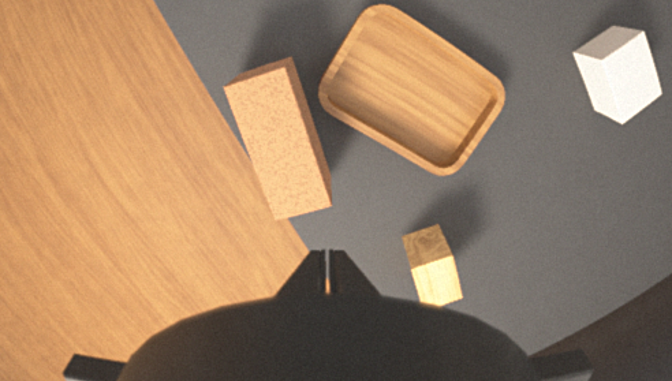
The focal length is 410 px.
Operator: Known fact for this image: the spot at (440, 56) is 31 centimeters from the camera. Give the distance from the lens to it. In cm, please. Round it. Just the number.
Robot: 31
